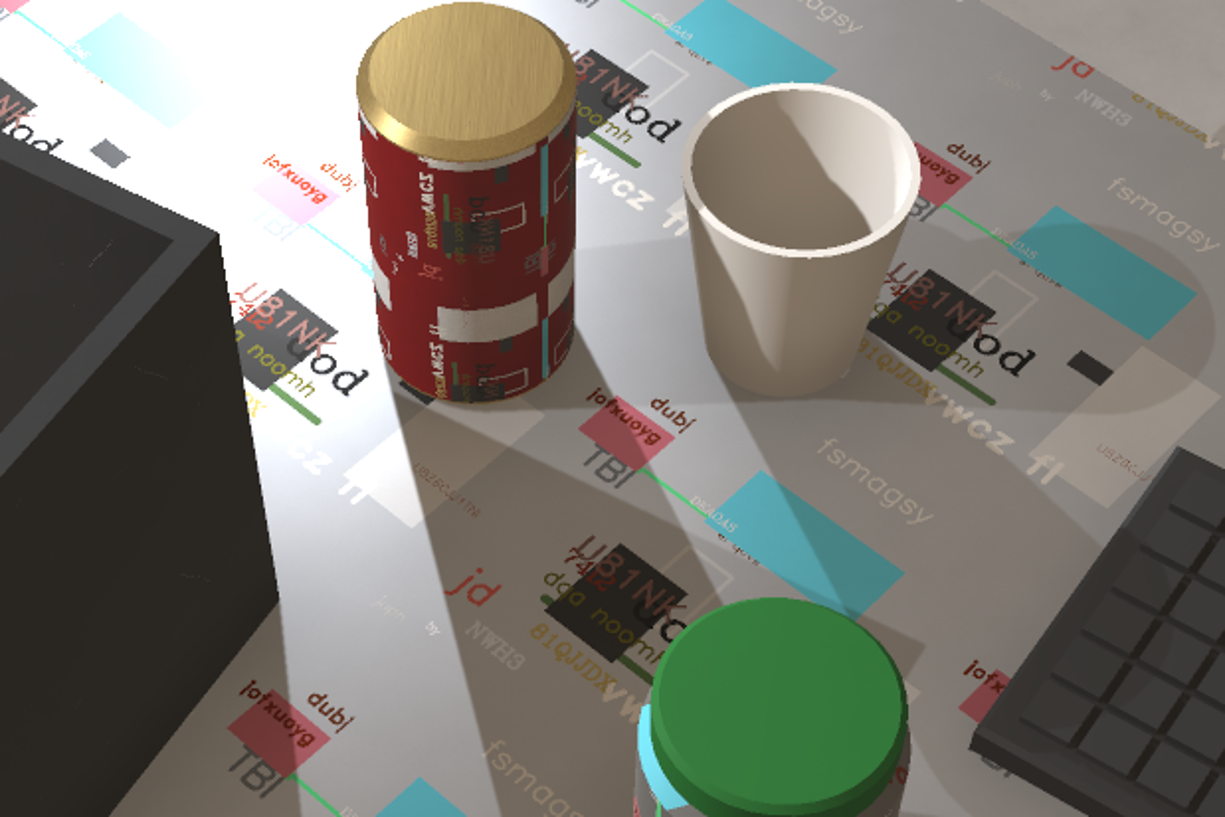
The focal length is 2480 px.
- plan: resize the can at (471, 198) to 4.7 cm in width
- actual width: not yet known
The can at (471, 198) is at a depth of 73.7 cm.
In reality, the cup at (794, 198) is 6.6 cm wide.
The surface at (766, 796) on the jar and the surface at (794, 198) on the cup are 27.8 cm apart.
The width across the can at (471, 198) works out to 6.4 cm.
